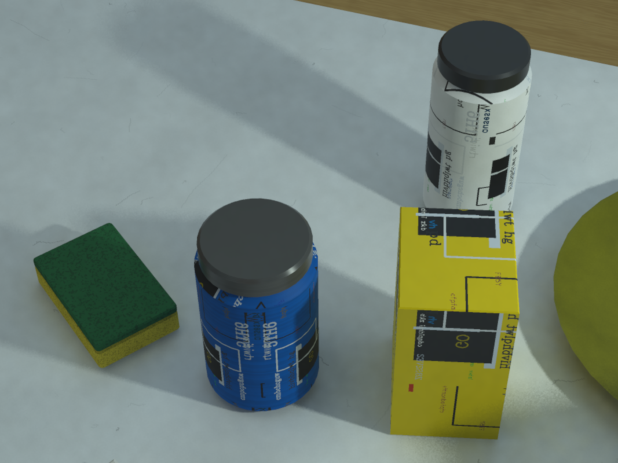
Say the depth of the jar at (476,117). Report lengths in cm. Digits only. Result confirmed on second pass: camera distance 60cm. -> 60
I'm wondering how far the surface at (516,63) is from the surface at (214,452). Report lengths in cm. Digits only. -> 22.5
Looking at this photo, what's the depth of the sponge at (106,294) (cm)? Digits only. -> 61.2
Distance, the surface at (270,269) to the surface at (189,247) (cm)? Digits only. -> 14.2
